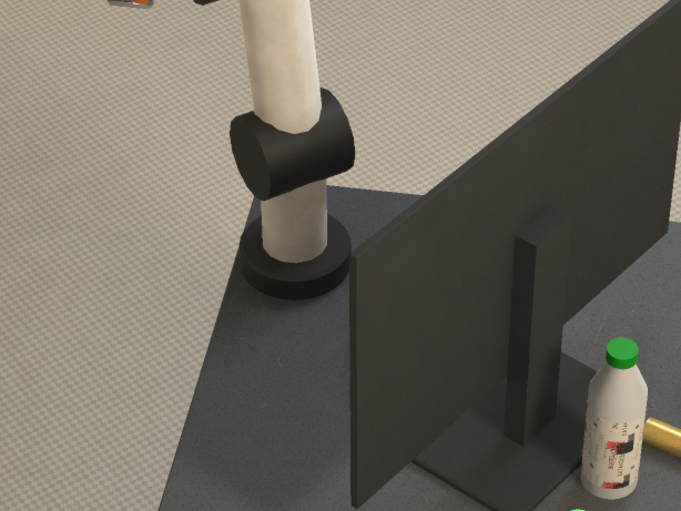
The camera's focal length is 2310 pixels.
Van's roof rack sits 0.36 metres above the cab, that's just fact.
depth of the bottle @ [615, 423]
2.2 metres from the camera.
